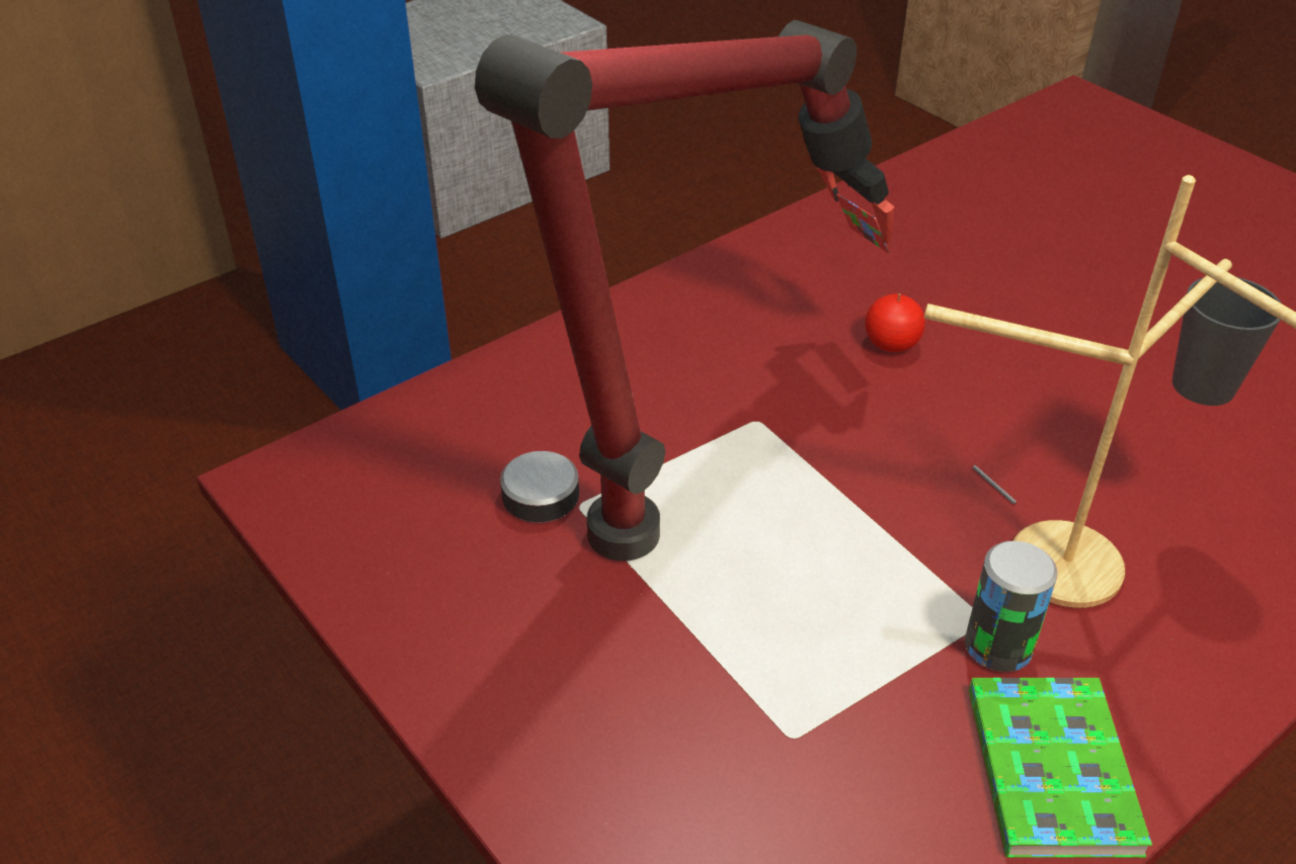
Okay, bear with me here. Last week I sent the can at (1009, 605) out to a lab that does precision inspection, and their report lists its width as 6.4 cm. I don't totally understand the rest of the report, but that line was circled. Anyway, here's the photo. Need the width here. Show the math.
Actual span ≈ 6.4 cm (your figure)
Answer: 6.4 cm
